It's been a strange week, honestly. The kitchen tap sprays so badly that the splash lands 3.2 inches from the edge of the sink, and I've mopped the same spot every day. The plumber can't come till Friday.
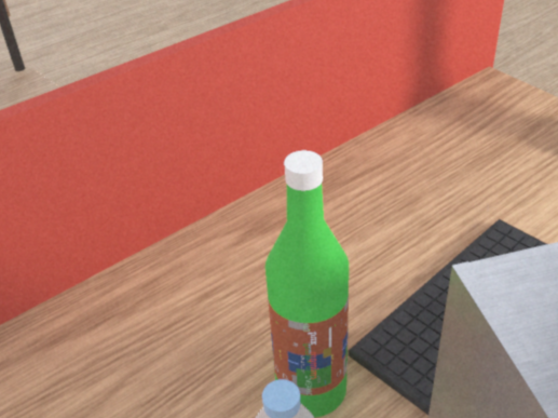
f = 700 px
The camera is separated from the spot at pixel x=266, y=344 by 31.4 inches.
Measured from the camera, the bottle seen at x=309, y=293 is 23.6 inches away.
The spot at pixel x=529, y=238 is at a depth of 34.7 inches.
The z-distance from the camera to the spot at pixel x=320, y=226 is 23 inches.
